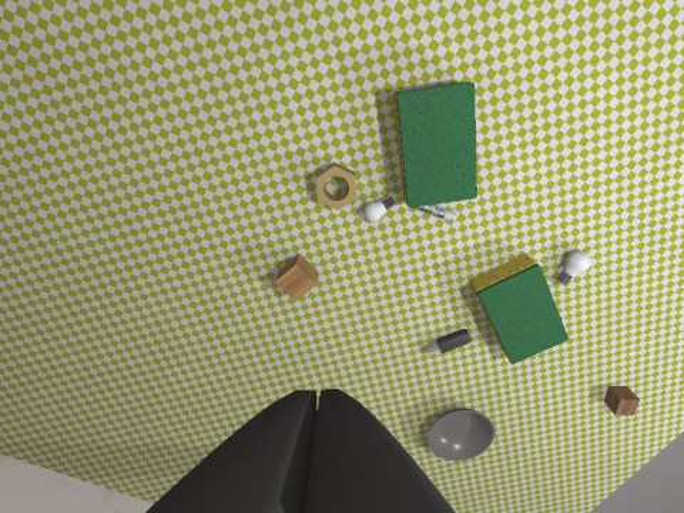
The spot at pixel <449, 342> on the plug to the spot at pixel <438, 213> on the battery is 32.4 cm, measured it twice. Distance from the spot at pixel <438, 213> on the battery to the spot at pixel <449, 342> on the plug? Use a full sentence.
The direct distance between the spot at pixel <449, 342> on the plug and the spot at pixel <438, 213> on the battery works out to 32.4 cm.

